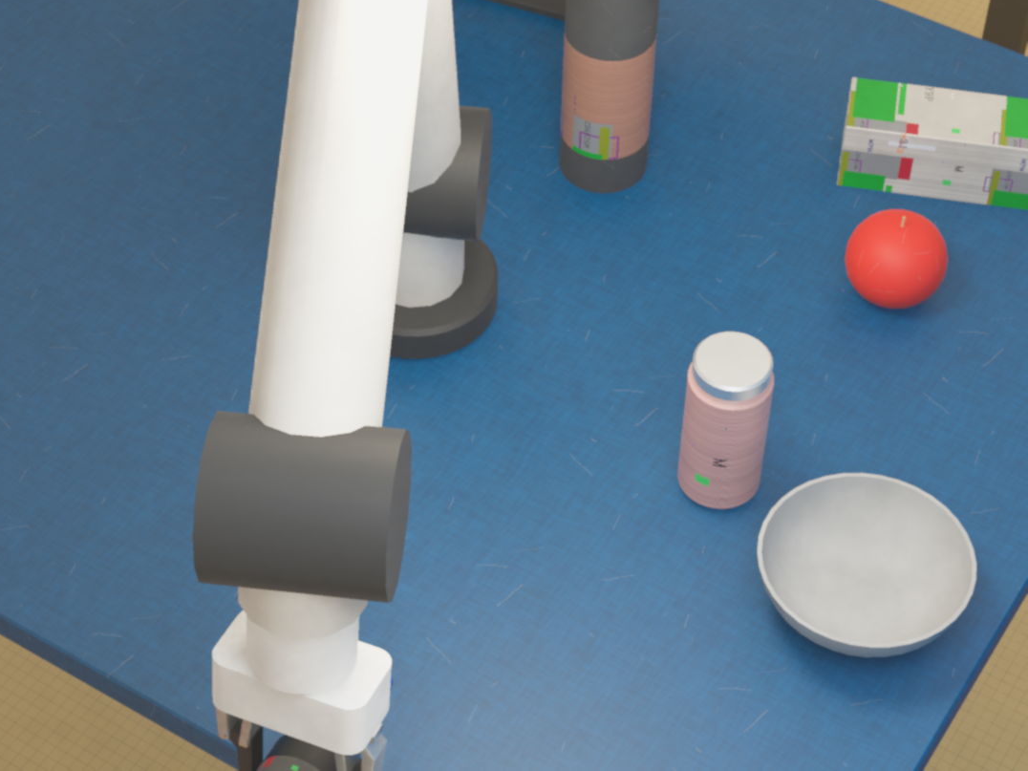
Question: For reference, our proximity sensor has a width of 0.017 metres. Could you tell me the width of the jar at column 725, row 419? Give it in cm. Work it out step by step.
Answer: Depth ~ 177.0 cm
Endpoints: (684, 415), (768, 424)
Span in the image = sqrt((768 - 684)**2 + (424 - 415)**2) = 84 px
Focal length ~ 2400 px
True span = depth * span in the image / focal length = 177.0 * 84 / 2400 = 6.2 cm
